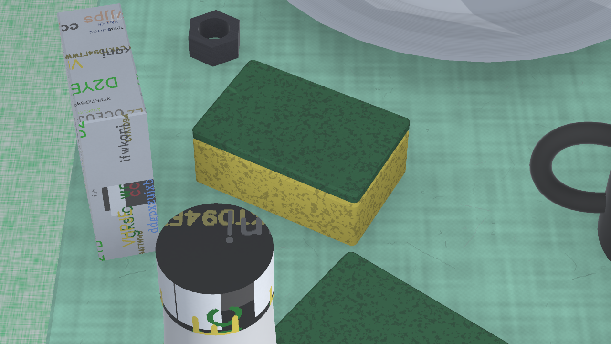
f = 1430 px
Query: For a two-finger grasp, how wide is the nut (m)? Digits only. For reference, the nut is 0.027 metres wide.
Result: 0.027
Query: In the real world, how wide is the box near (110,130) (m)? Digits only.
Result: 0.031
